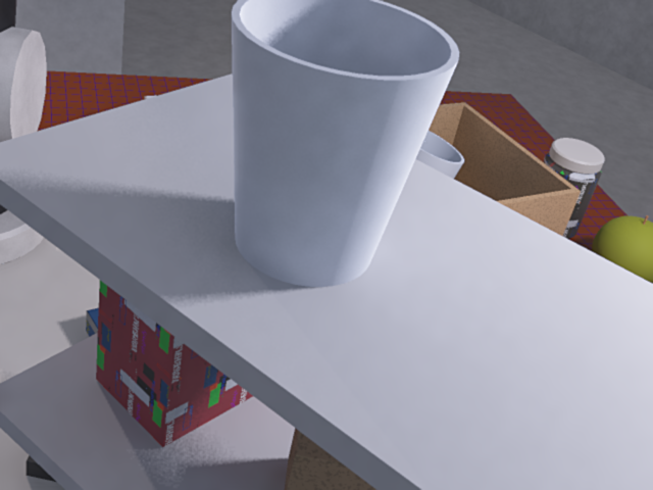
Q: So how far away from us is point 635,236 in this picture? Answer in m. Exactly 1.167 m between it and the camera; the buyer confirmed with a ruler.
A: 1.167 m.
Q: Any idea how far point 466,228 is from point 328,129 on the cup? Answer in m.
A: 0.167 m.
